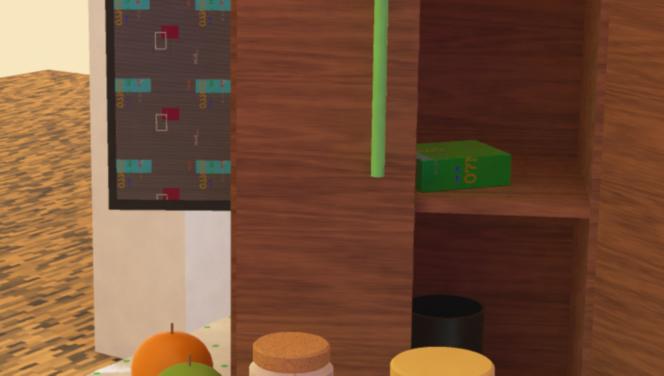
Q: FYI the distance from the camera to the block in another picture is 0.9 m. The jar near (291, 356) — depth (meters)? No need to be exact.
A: Estimated at 1.2 m.
